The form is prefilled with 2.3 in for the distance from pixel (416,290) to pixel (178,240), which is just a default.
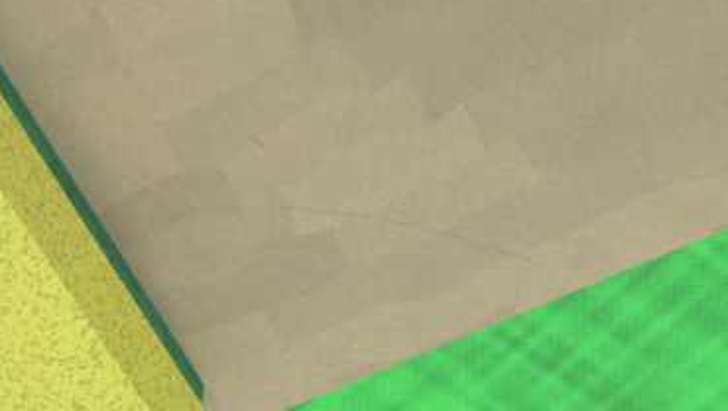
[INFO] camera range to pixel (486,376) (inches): 10.1
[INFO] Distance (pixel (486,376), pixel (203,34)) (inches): 3.9
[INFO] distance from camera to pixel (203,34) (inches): 8.1
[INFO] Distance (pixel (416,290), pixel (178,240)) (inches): 1.9
